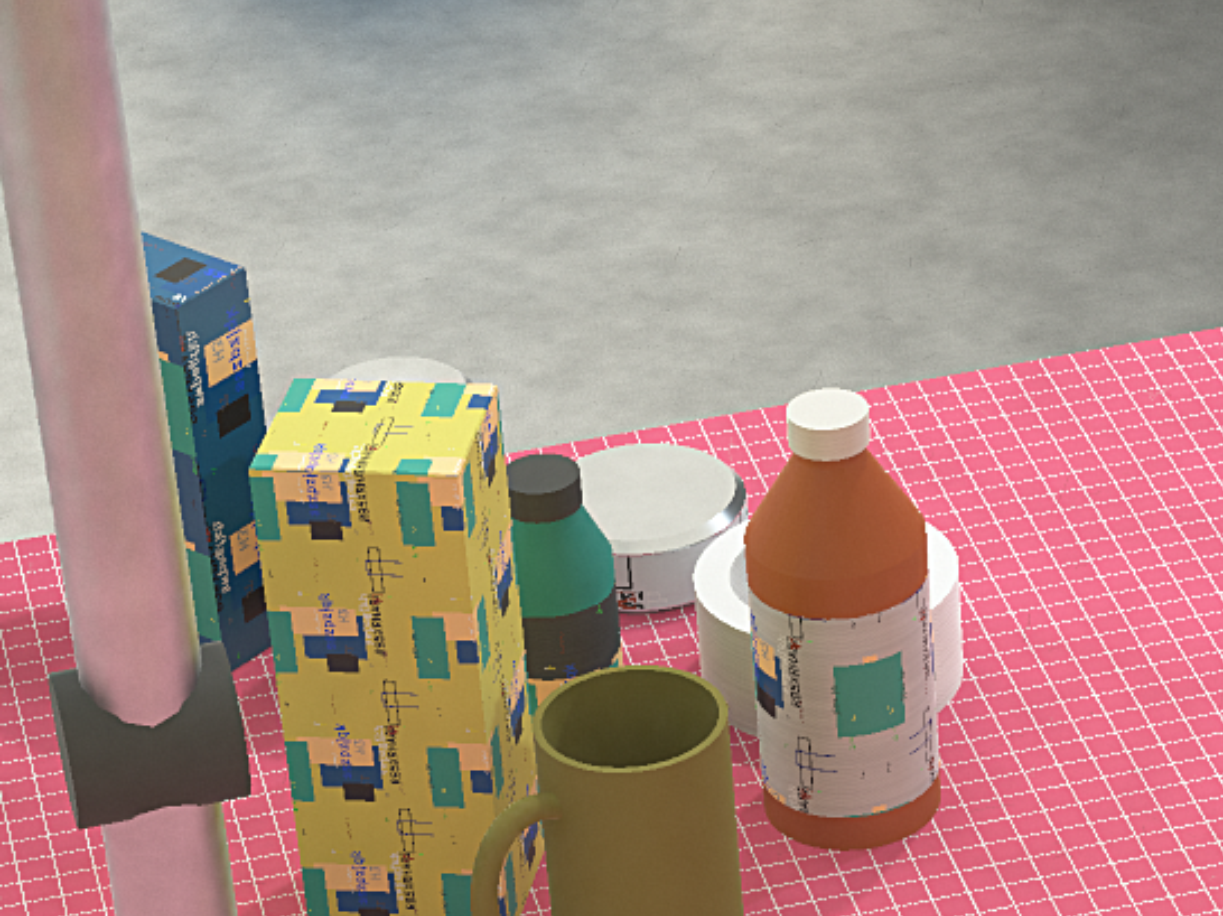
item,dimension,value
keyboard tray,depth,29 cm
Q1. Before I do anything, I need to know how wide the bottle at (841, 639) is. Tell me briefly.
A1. The width across the bottle at (841, 639) works out to 7 cm.

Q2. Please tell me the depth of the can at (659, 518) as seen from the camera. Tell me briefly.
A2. The distance from the camera to the can at (659, 518) is 207 cm.

